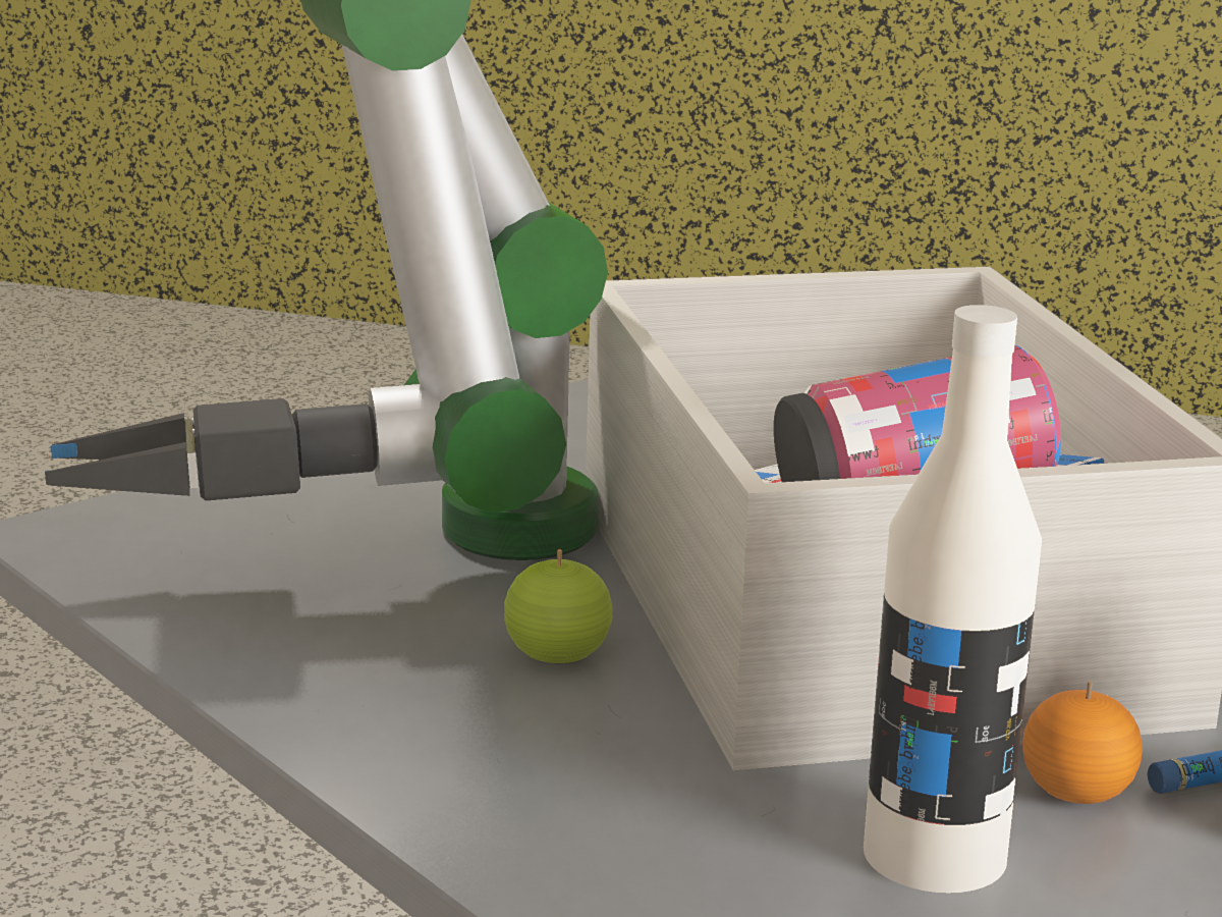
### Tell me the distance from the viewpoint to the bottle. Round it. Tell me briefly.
Seen from the camera, the bottle lies at a depth of 109 cm.

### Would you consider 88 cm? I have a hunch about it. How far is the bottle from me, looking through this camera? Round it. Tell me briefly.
The depth of the bottle is 109 cm.

